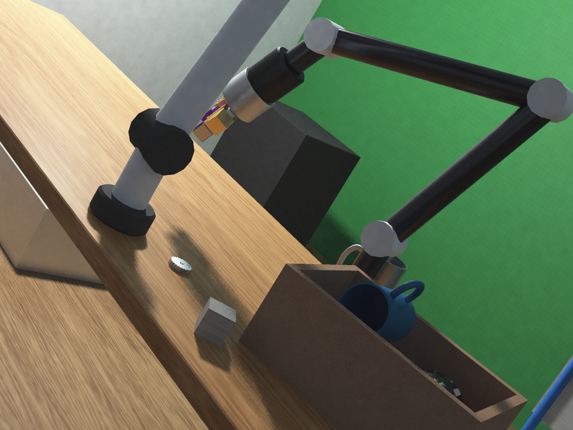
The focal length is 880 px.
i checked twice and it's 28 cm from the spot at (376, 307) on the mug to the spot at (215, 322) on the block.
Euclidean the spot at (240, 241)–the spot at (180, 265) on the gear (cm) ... 34
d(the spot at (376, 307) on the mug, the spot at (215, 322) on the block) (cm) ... 28
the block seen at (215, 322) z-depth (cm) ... 124
